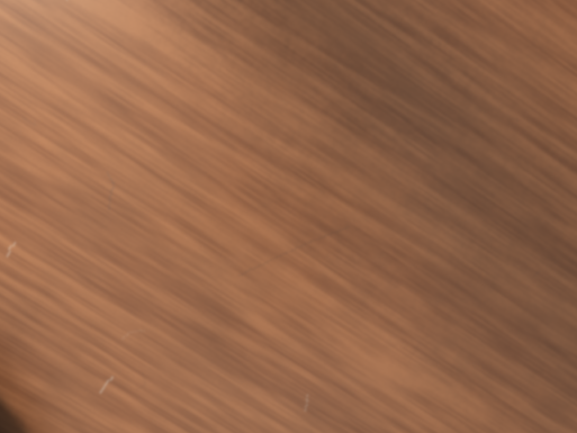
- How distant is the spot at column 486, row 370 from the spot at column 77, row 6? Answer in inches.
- 9.3 inches
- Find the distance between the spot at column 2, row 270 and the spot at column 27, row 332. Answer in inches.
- 1.2 inches
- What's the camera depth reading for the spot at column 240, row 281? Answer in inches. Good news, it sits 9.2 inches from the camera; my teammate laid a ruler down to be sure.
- 9.2 inches
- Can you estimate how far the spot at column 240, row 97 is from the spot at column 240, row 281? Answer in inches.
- 3.1 inches
